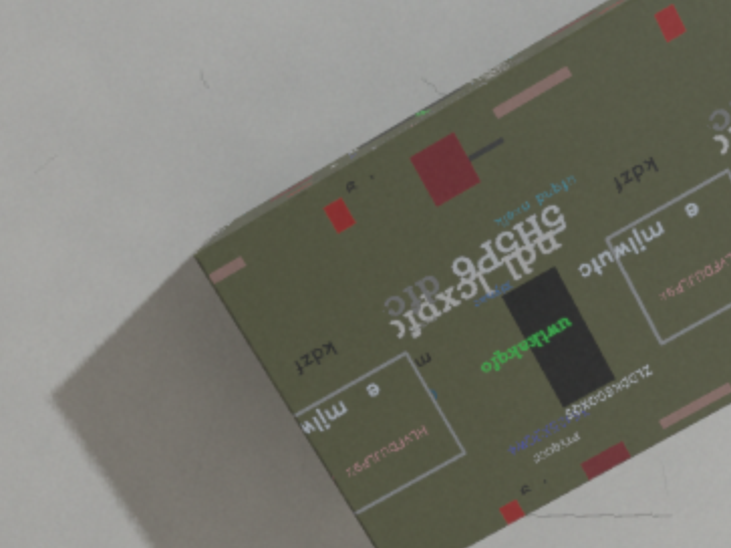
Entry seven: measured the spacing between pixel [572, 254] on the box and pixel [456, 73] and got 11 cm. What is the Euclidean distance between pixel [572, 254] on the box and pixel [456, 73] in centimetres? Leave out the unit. 11
